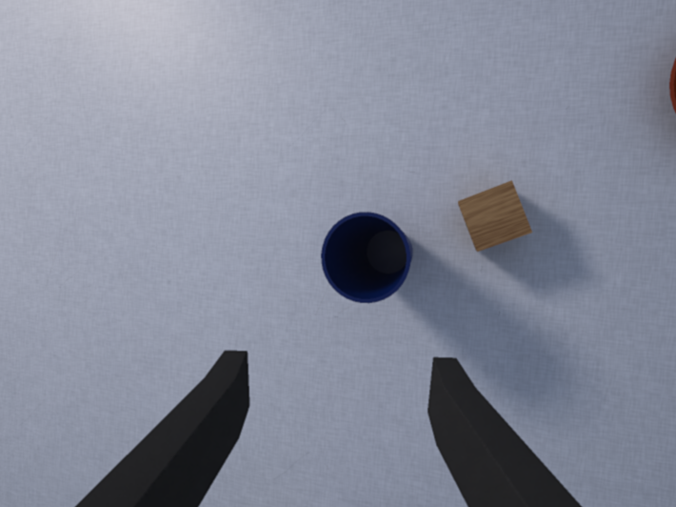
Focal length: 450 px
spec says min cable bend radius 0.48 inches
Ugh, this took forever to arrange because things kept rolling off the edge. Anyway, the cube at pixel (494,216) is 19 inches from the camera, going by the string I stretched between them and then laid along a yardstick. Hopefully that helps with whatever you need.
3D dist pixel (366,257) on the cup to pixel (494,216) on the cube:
7 inches
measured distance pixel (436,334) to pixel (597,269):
8 inches
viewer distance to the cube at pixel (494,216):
19 inches
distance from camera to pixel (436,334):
22 inches
